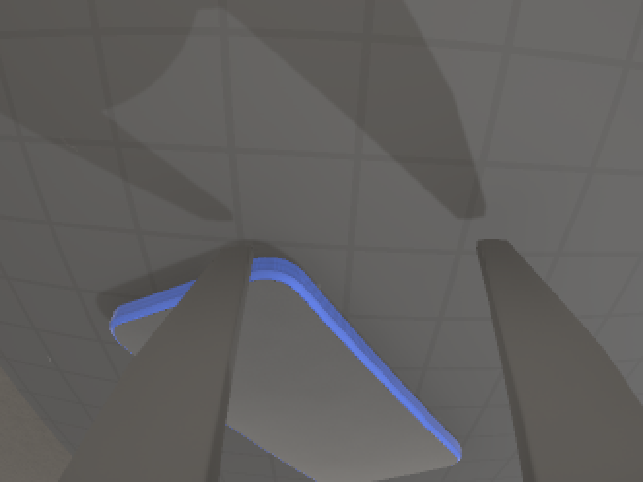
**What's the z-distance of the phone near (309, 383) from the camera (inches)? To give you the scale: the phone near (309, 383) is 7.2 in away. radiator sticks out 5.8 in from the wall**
7.2 in.

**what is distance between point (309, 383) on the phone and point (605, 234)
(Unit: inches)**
4.3 in.

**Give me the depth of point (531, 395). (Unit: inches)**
3.8 in.

